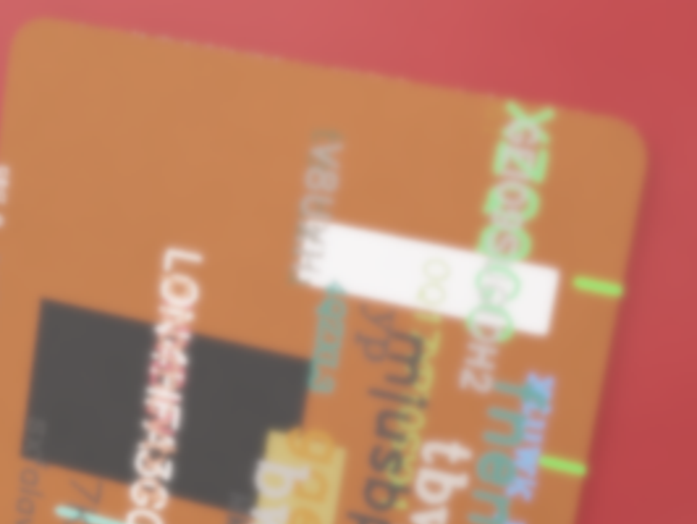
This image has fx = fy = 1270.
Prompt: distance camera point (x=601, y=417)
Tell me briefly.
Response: Roughly 104mm.

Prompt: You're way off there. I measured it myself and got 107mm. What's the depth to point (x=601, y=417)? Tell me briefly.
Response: 107mm, as you mentioned.

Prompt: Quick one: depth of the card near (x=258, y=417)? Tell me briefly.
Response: 112mm from the camera.

